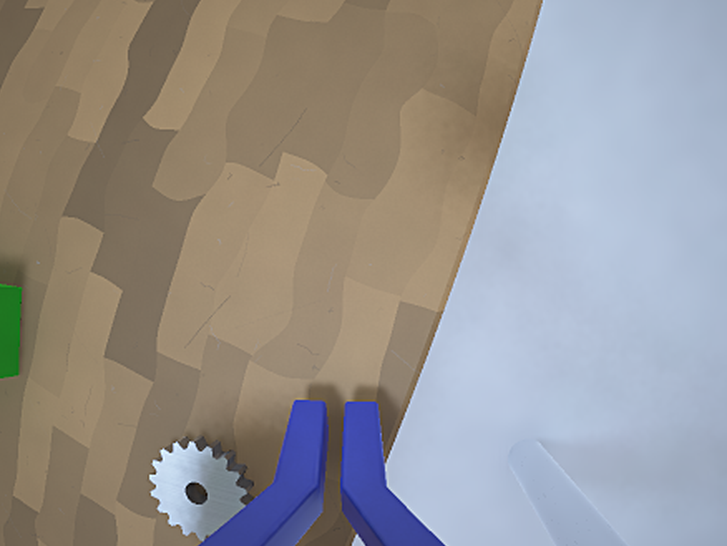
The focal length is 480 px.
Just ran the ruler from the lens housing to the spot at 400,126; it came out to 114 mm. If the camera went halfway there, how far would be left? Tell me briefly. That would be 57 mm.
